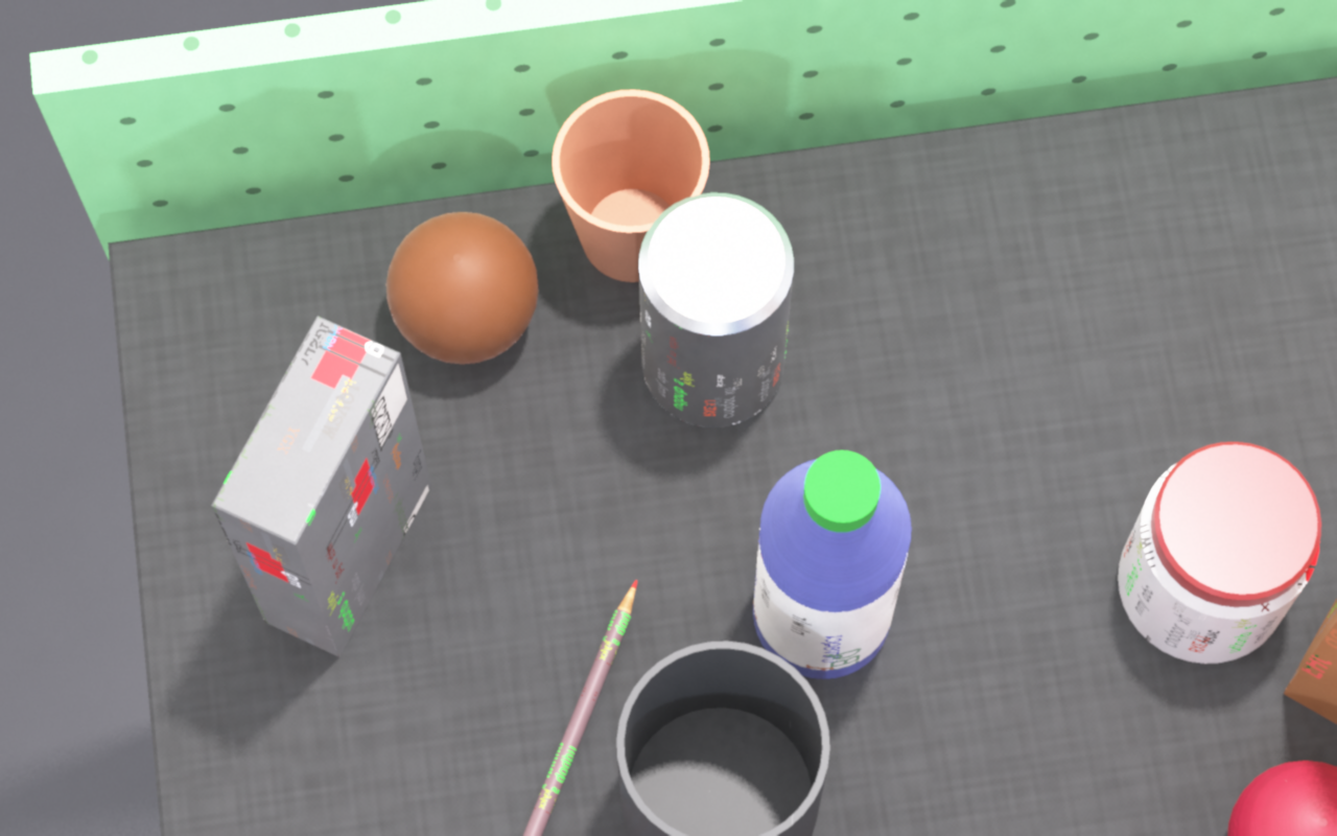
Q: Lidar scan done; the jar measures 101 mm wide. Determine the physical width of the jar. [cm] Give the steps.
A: Actual span ~ 10.1 cm (your figure)
So the width is 10.1 cm.
